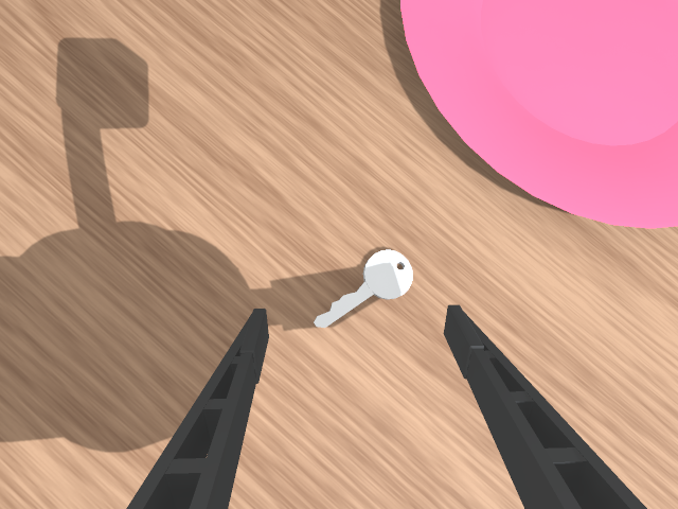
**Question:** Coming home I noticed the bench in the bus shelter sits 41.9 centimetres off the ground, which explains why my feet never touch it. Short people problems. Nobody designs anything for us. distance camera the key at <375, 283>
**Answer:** 17.1 centimetres.

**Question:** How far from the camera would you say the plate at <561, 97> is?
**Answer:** 20.5 centimetres.

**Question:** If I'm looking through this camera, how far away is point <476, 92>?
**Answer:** 19.1 centimetres.

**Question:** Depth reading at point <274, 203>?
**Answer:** 17.7 centimetres.

